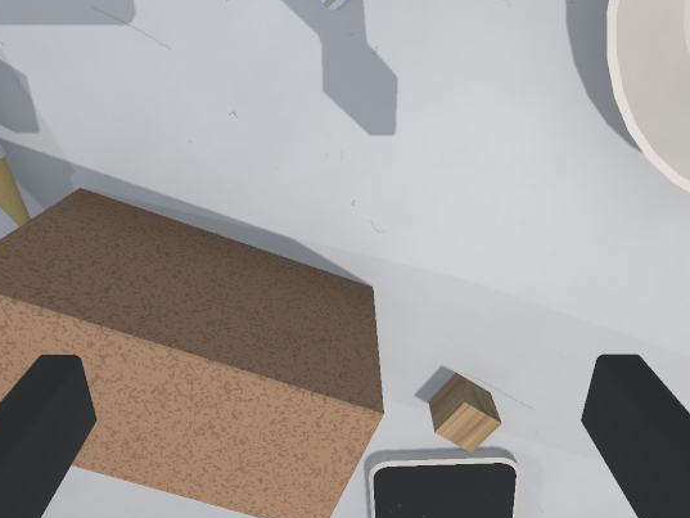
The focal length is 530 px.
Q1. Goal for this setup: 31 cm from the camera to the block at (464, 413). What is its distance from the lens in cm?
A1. 23.1 centimeters

